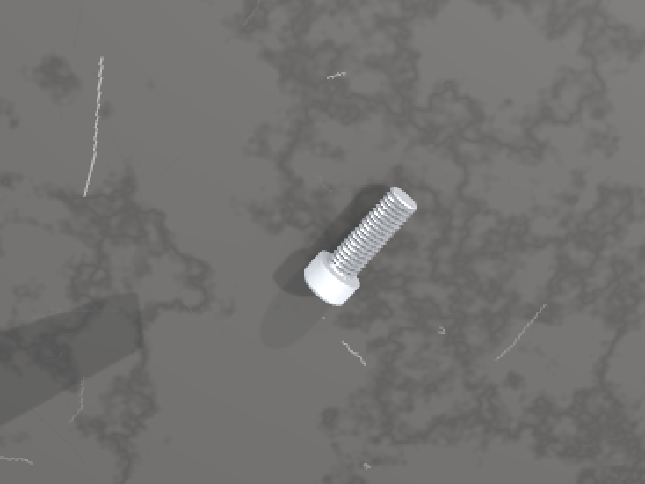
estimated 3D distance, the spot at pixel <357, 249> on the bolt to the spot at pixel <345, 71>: 31 mm.
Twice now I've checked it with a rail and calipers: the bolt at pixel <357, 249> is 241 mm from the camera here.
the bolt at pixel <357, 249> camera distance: 241 mm.
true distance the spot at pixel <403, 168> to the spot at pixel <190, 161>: 38 mm.
